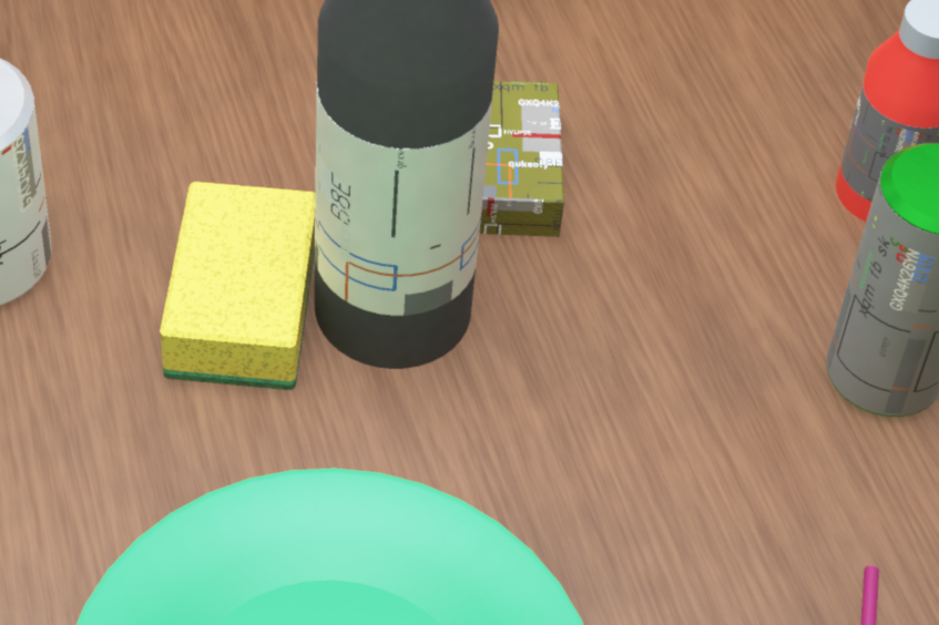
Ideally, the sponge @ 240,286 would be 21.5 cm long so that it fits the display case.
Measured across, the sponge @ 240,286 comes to 6.4 cm.
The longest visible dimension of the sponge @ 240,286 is 9.9 cm.
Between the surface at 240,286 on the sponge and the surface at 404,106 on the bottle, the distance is 15.8 cm.
